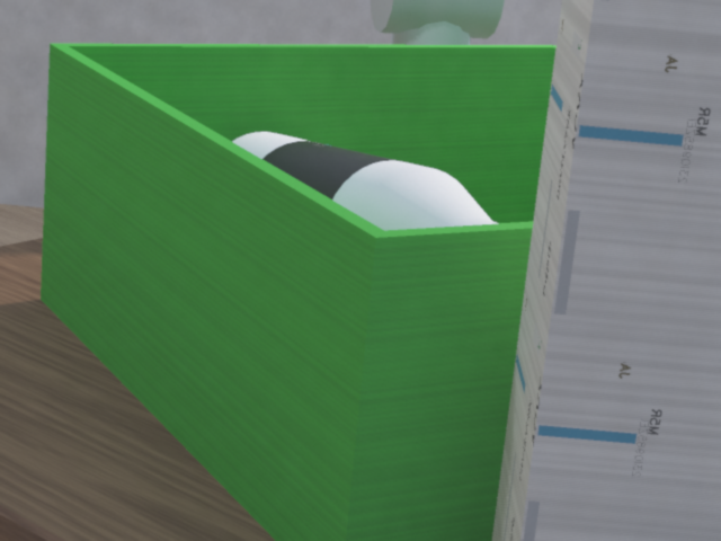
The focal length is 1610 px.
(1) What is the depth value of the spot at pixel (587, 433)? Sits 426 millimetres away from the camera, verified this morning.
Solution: 426 millimetres.
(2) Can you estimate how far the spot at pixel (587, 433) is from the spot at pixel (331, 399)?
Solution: 99 millimetres.
